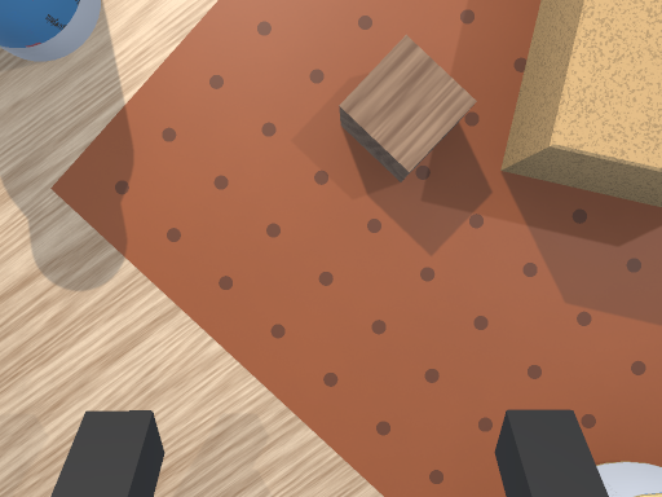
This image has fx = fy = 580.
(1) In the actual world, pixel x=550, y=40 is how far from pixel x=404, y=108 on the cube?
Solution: about 5.1 centimetres
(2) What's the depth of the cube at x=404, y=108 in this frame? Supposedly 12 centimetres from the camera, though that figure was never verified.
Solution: about 18.2 centimetres
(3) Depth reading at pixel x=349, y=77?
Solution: about 21.2 centimetres
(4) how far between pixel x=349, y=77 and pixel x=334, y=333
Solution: about 9.4 centimetres
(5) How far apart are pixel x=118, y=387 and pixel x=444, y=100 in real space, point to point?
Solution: about 15.4 centimetres
